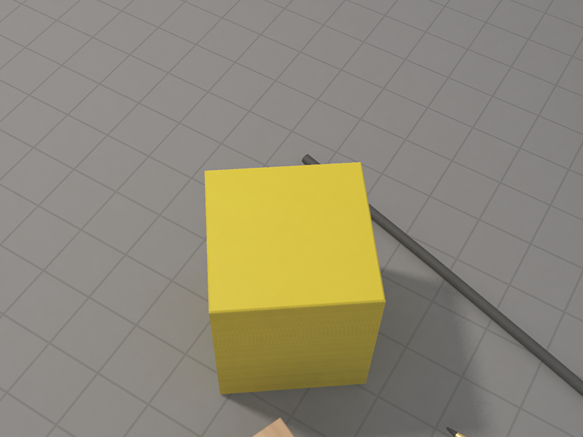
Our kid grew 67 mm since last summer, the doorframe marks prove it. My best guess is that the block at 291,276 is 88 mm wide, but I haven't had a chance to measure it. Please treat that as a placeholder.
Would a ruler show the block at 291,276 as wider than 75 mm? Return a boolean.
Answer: false
